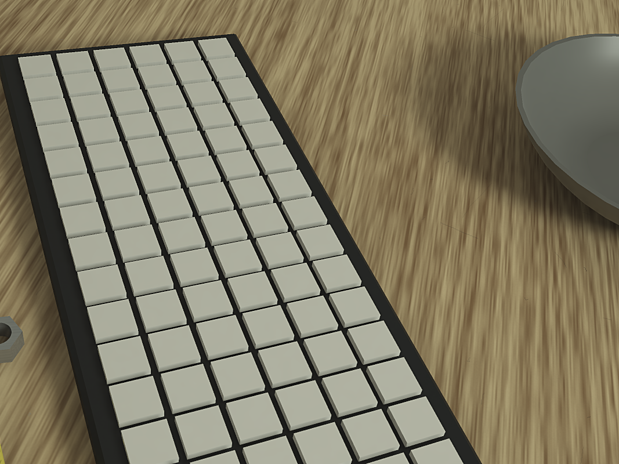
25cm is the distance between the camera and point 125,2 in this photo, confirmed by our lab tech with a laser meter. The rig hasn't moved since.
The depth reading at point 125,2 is 25cm.
